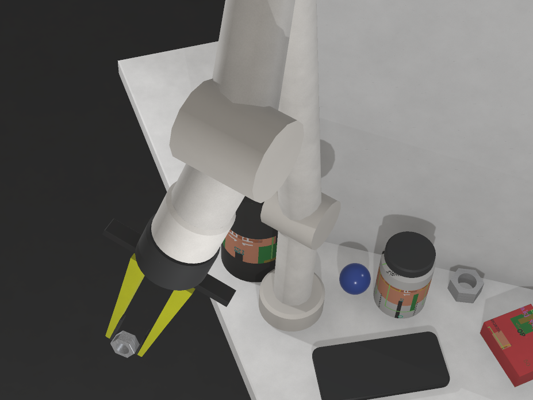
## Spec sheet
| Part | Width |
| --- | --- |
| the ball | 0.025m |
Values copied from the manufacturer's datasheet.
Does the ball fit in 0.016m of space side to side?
No.

